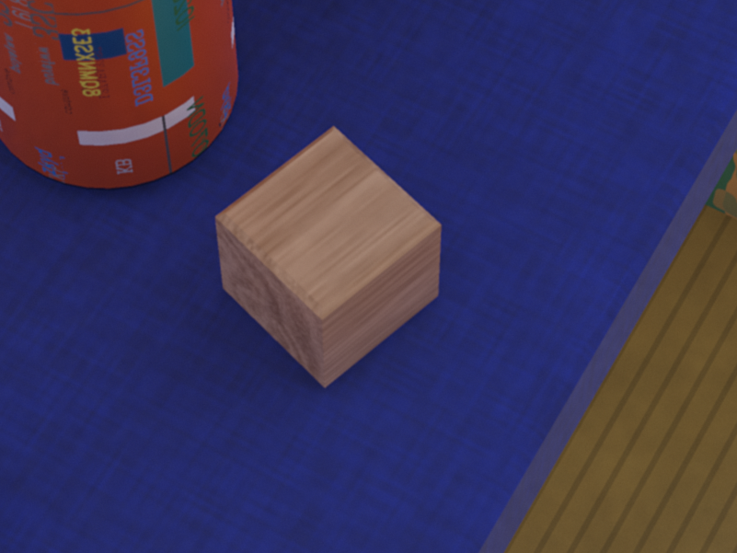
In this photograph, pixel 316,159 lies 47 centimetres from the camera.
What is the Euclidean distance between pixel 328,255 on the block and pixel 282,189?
The distance from pixel 328,255 on the block to pixel 282,189 is 1.7 centimetres.
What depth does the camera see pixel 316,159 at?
The camera sees pixel 316,159 at a depth of 47 centimetres.
